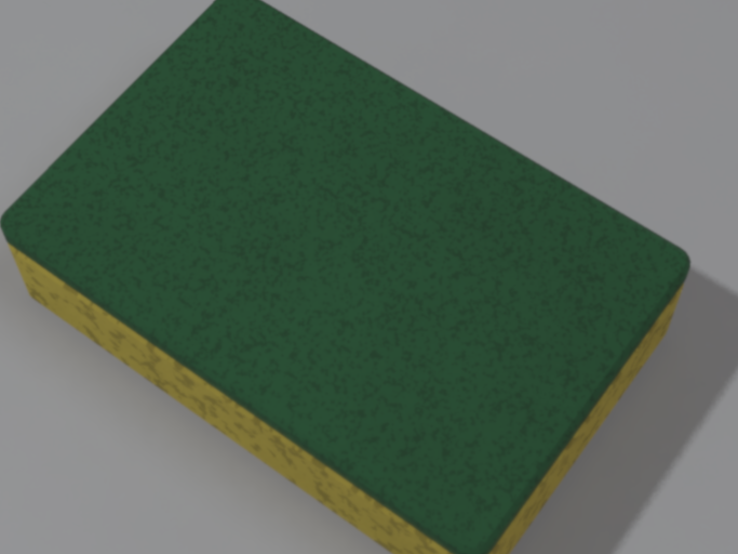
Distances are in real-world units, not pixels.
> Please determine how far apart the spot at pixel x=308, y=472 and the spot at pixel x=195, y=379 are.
2.7 cm.
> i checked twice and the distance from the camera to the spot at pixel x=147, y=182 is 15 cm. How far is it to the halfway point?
7.5 cm.
